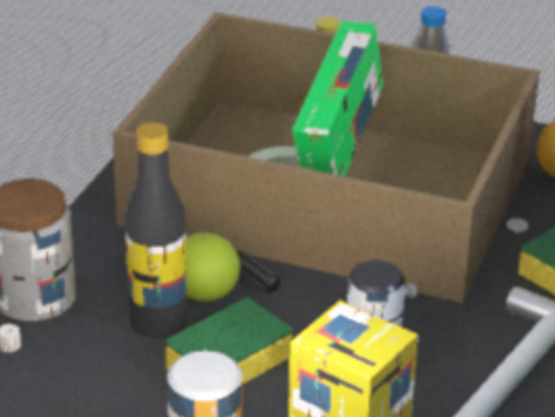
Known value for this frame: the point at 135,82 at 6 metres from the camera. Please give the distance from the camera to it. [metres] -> 6
